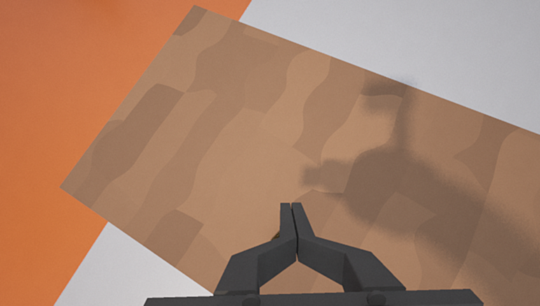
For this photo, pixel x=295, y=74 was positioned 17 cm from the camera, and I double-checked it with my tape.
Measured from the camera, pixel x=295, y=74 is 17 cm away.
